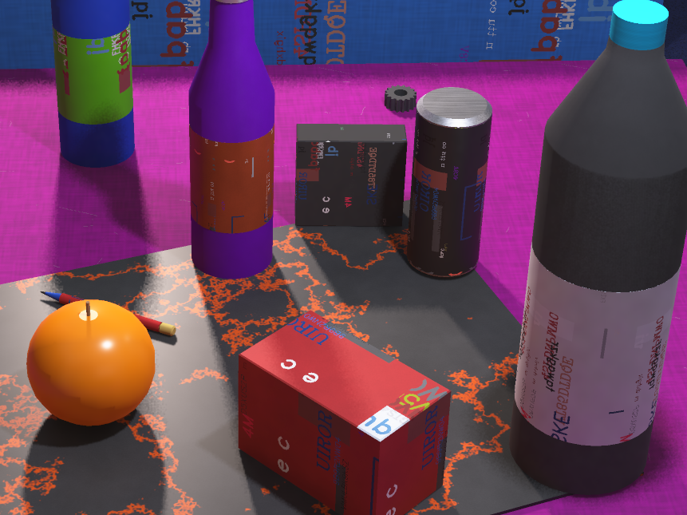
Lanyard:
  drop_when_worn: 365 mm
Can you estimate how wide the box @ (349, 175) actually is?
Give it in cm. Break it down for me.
Distance from the camera ≈ 129.3 cm
Opposite edges: (295, 174), (405, 175)
Apparent size = √((405 − 295)² + (175 − 174)²) = 110 px
Focal length ≈ 1730 px
True size = distance from the camera × apparent size ÷ focal length = 129.3 × 110 ÷ 1730 = 8.2 cm
